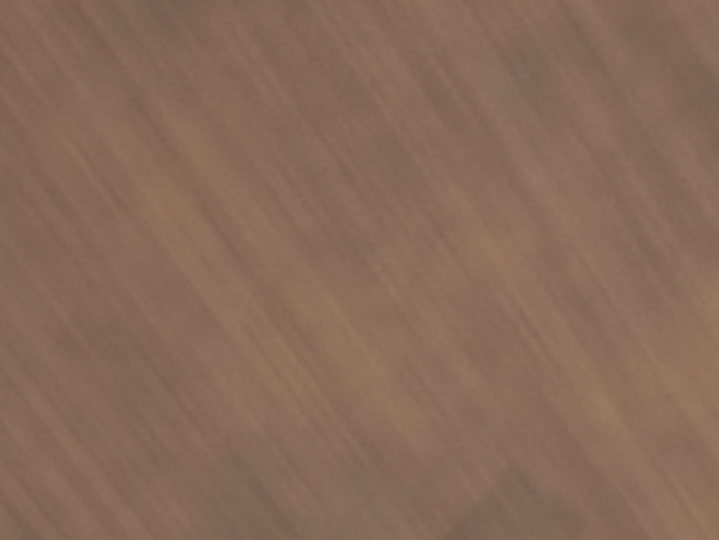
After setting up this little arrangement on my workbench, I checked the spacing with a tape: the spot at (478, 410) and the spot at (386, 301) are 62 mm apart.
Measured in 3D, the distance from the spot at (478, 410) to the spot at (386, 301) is 62 mm.
